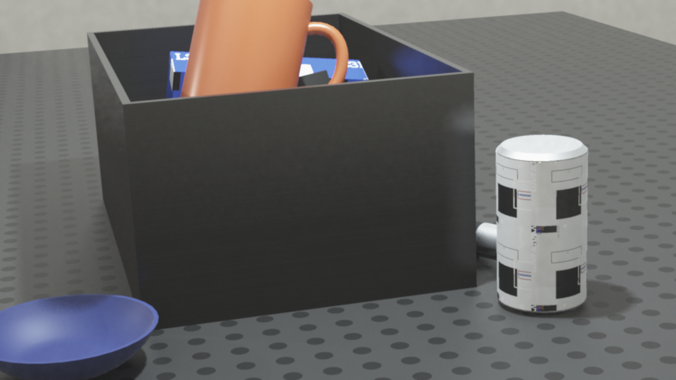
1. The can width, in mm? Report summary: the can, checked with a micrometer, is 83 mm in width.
83 mm
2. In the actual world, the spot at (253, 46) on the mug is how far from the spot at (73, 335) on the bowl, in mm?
Approx. 324 mm
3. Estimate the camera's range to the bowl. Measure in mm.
Approx. 1153 mm
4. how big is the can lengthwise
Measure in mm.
Approx. 169 mm
